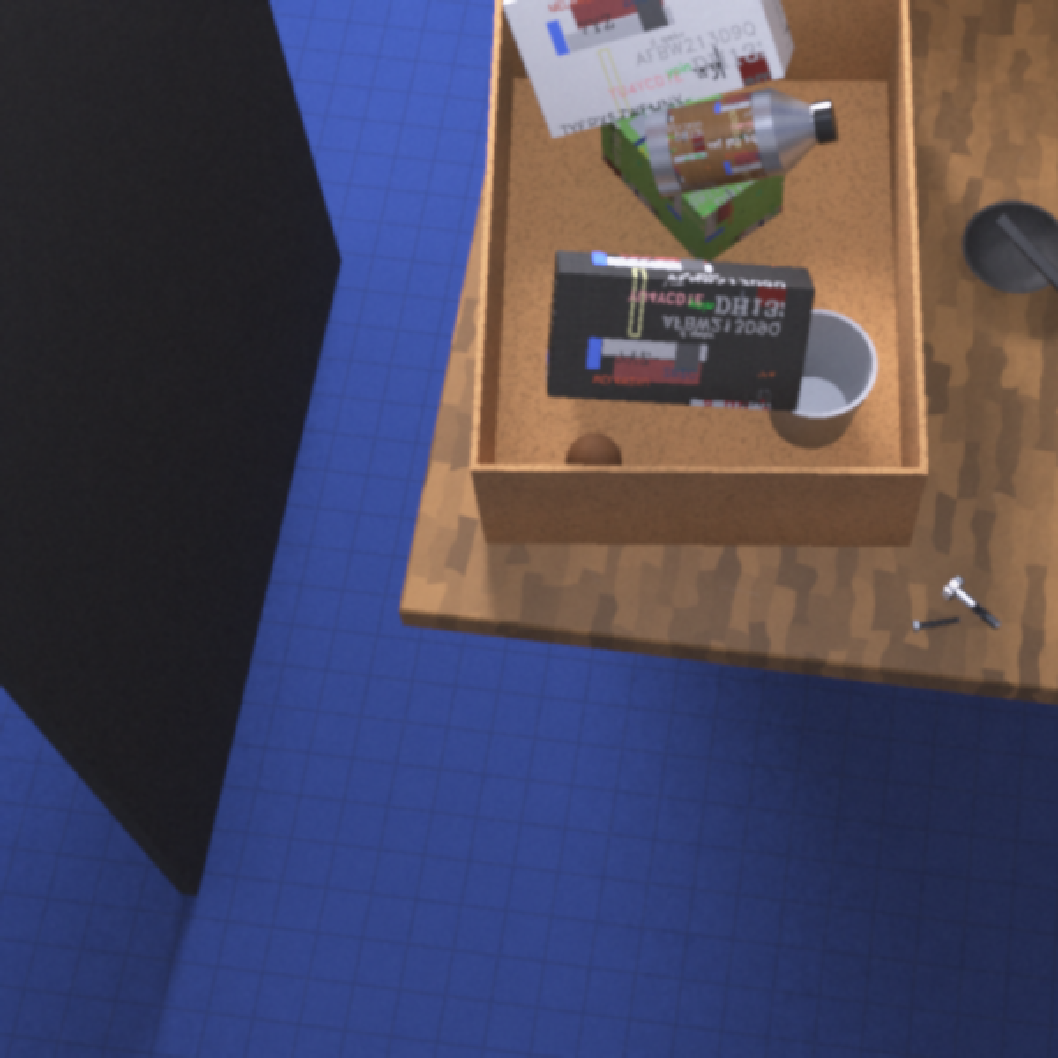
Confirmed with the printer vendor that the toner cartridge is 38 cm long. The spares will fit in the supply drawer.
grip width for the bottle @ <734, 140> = 6 cm.
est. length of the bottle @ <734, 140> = 13 cm.
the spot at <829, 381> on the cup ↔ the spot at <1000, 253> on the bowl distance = 17 cm.
